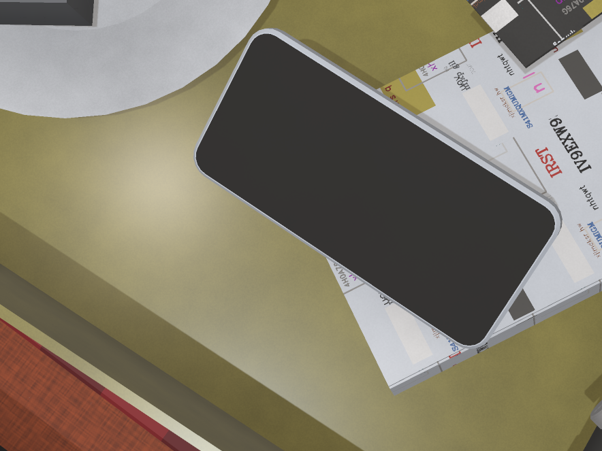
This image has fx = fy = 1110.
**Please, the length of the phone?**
About 6 inches

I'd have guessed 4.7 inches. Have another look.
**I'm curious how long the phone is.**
About 6 inches

